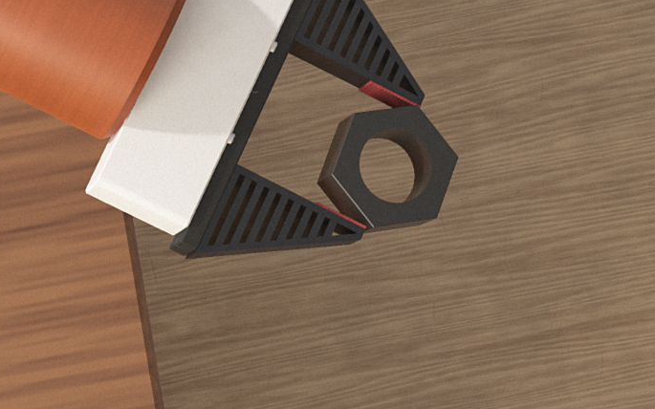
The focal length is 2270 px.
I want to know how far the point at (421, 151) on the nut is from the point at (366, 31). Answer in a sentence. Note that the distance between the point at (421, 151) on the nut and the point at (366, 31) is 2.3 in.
In the real scene, the point at (421, 151) on the nut and the point at (366, 31) are separated by 2.3 in, point to point.
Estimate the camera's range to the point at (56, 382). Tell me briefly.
The point at (56, 382) is at a depth of 52.2 in.
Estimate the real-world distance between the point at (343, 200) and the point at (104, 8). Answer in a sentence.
A string stretched from the point at (343, 200) to the point at (104, 8) would measure 5.4 in.
